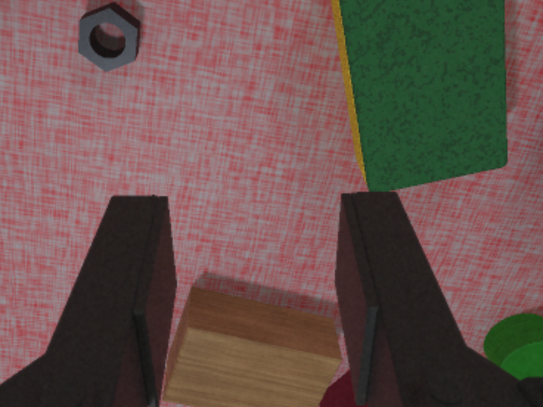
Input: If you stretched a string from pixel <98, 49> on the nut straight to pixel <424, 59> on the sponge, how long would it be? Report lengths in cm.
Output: 14.8 cm
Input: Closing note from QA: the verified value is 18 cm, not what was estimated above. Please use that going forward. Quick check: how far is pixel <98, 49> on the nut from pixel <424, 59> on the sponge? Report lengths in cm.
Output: 18 cm
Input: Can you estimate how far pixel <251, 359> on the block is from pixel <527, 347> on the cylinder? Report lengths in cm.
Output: 20.1 cm
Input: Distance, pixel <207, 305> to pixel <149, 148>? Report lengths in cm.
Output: 11.9 cm
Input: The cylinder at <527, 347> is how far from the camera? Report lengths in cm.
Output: 45.3 cm
